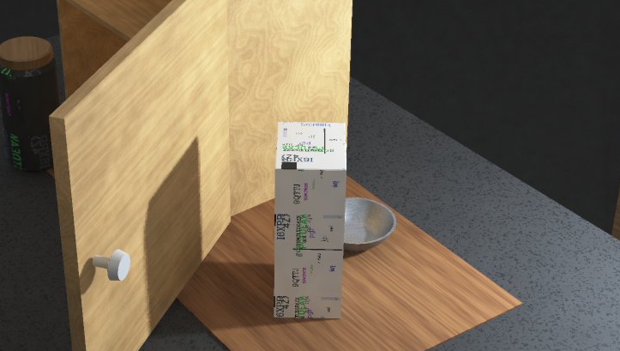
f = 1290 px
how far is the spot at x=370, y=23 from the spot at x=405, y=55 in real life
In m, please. 0.23
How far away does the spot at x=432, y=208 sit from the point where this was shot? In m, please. 1.5
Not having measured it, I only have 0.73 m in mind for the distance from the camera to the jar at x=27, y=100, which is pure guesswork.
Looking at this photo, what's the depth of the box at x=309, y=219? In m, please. 1.25
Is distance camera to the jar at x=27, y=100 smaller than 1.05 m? no
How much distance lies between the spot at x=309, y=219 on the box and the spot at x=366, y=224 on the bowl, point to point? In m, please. 0.21
